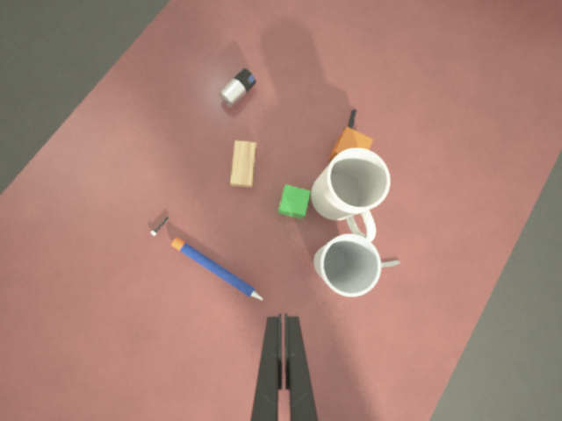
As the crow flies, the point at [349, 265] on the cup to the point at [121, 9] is 150.6 cm.
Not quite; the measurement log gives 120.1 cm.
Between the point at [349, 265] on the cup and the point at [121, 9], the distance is 120.1 cm.
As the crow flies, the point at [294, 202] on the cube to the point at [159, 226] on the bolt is 14.2 cm.
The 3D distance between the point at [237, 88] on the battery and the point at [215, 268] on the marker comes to 19.3 cm.
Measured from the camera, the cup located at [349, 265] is 30.4 cm away.
